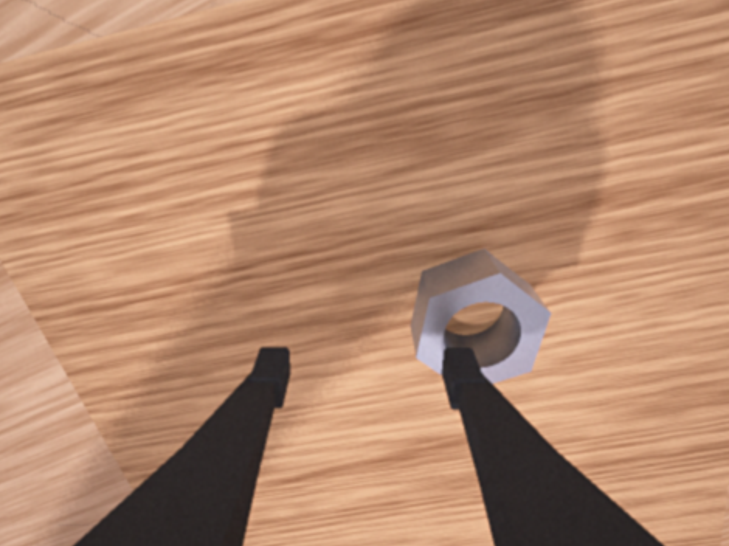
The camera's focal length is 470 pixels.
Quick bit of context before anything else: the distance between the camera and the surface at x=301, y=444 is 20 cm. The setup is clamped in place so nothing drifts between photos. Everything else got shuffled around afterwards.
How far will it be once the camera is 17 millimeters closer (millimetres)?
183

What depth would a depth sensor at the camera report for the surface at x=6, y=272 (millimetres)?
166

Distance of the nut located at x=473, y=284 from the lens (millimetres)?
146

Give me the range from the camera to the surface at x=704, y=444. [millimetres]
201

